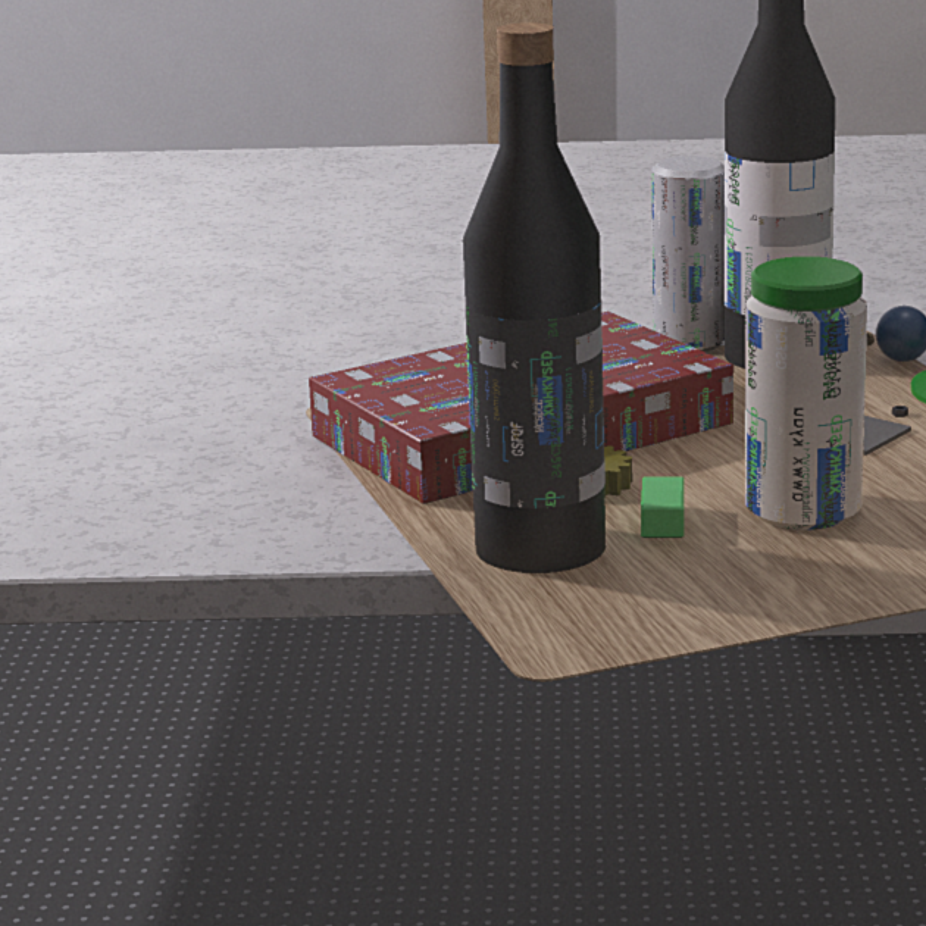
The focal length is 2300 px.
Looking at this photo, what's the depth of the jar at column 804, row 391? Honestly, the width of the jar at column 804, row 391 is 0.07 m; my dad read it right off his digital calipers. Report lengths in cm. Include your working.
True size ≈ 7.0 cm, as given
Endpoints: (746, 391), (863, 394)
Size in pixels = sqrt((863 - 746)^2 + (394 - 391)^2) = 117 px
Depth = focal length * true size / size in pixels = 2300 * 7.0 / 117 = 137.6 cm
